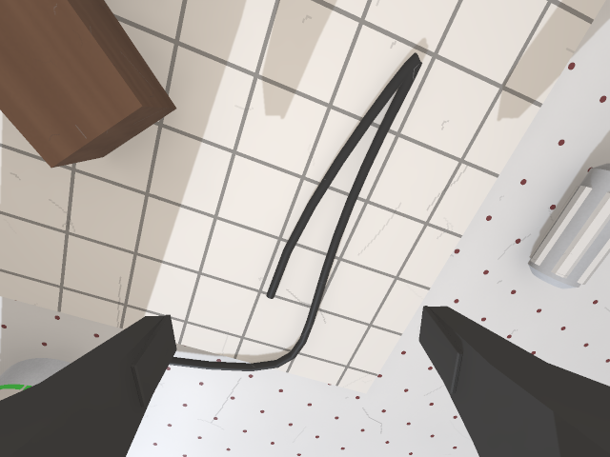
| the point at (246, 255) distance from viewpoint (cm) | 12.2 |
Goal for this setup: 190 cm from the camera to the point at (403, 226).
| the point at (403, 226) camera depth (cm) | 11.9 |
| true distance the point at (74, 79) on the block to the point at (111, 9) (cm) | 3.3 |
